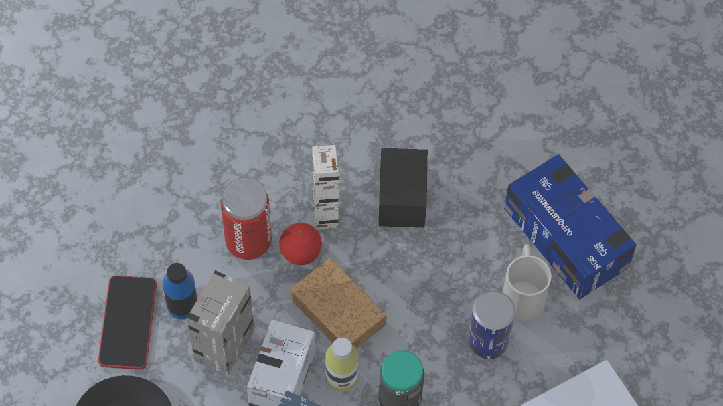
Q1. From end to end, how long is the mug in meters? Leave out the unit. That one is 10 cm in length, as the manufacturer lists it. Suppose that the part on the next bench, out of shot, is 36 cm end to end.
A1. 0.1

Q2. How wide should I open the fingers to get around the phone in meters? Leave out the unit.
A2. 0.07

